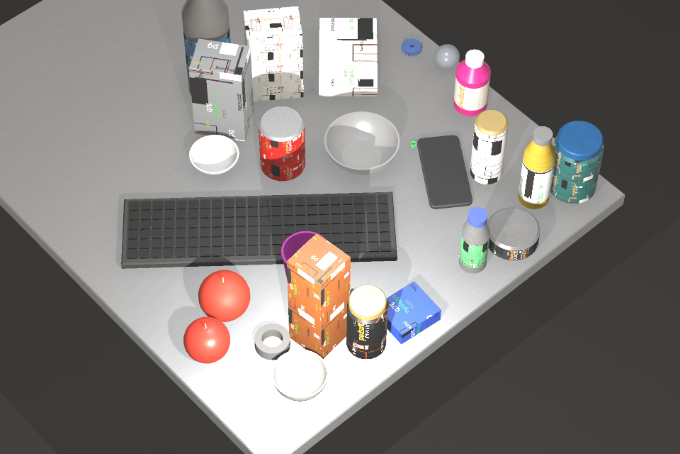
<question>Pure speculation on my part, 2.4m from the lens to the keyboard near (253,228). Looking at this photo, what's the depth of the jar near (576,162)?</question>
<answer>2.78m.</answer>
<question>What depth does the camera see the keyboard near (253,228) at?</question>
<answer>2.81m.</answer>
